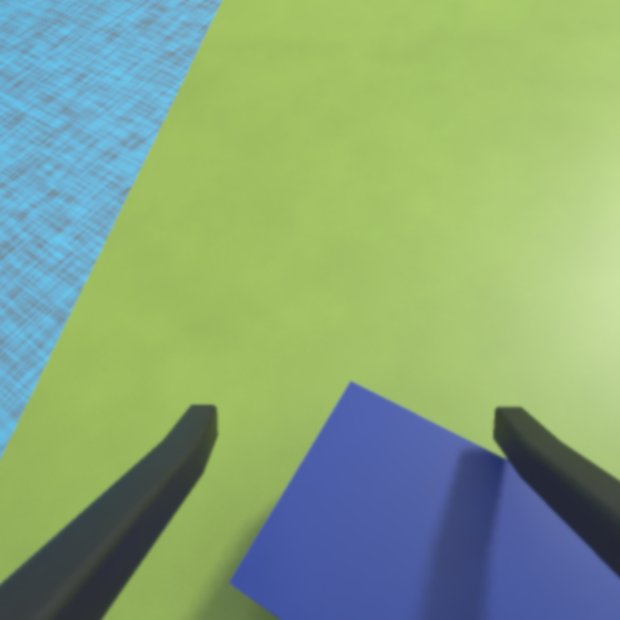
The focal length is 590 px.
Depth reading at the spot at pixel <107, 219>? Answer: 26 centimetres
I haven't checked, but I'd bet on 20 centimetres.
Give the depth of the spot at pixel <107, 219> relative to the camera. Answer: 26 centimetres
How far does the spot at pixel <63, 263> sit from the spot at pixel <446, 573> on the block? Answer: 19 centimetres
